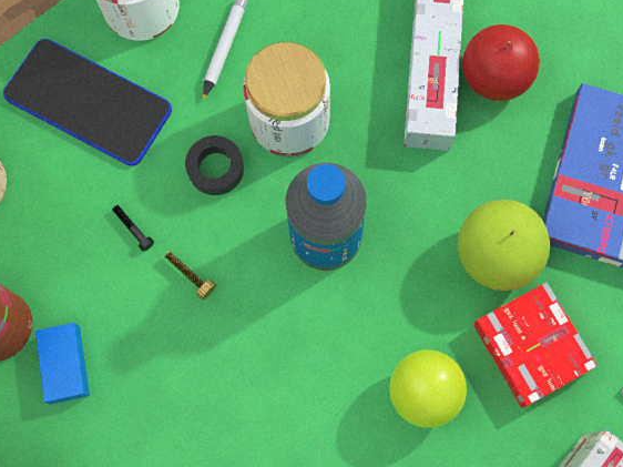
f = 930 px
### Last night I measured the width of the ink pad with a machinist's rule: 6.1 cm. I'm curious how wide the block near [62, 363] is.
approximately 3.8 cm

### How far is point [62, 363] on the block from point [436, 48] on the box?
approximately 45.3 cm

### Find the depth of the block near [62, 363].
approximately 82.8 cm

